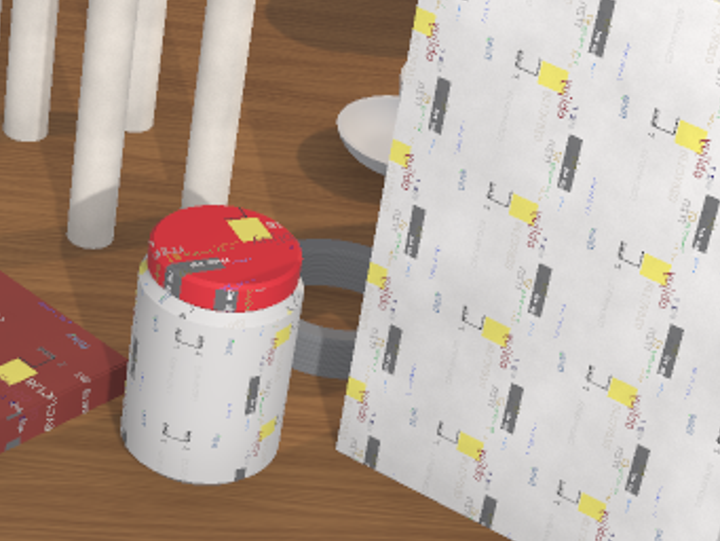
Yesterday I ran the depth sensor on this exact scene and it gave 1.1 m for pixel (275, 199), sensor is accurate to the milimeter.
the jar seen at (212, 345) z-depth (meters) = 0.87
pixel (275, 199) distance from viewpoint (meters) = 1.1
